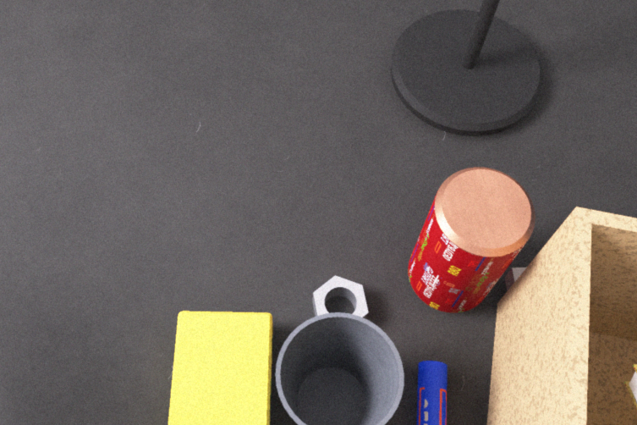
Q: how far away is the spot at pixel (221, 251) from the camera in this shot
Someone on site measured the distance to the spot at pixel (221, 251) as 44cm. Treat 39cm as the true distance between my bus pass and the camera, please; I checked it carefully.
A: The camera is 44cm from the spot at pixel (221, 251).
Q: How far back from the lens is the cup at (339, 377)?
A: It's 40.6cm away.
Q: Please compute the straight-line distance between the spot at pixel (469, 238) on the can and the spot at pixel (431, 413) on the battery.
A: 10.4cm
